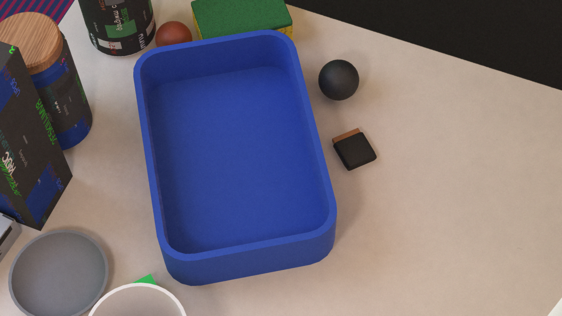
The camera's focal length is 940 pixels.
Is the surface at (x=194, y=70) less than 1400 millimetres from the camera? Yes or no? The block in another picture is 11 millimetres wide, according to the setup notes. Yes
